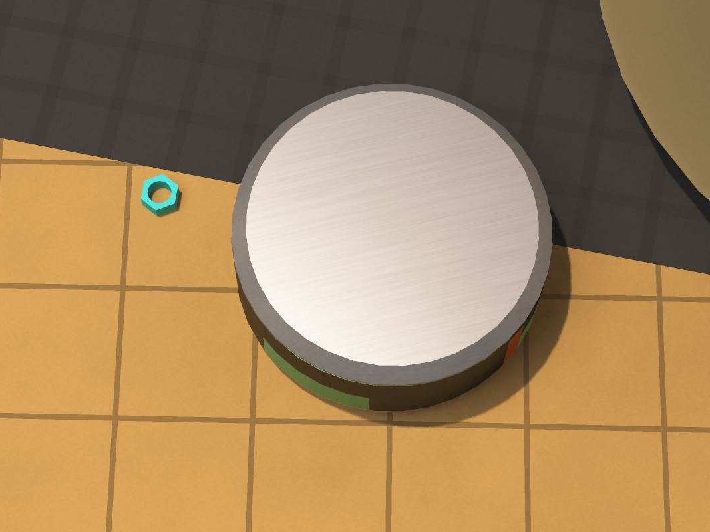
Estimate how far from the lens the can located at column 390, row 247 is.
20.2 inches
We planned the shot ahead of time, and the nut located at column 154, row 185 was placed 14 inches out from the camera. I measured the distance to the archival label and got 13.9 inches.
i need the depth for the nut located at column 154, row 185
14 inches
